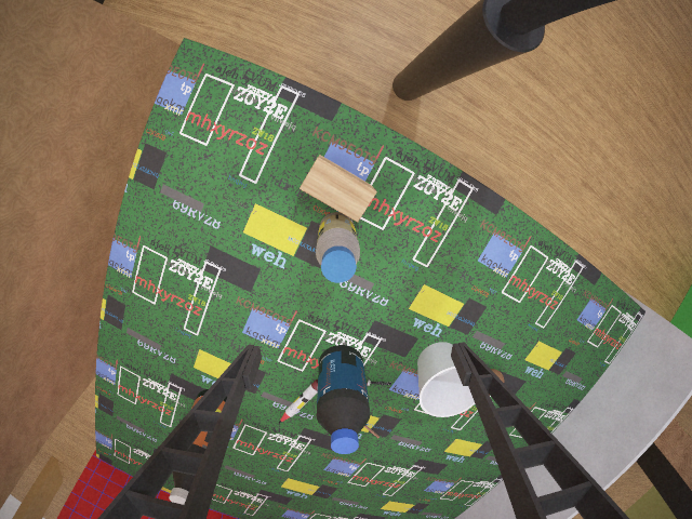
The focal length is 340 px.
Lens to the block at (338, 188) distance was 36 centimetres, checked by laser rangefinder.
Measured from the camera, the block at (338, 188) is 36 centimetres away.
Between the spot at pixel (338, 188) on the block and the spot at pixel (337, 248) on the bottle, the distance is 8.1 centimetres.
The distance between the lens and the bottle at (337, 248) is 31.1 centimetres.
